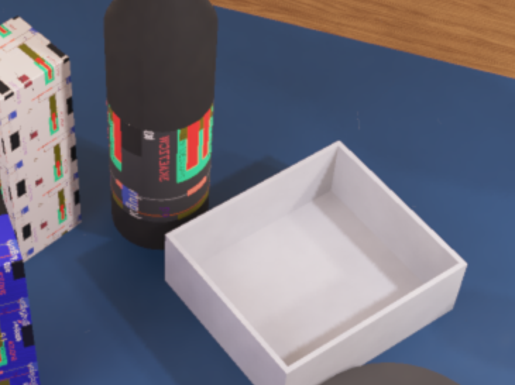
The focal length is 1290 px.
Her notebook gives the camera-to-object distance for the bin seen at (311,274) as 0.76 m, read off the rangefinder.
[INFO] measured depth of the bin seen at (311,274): 0.76 m
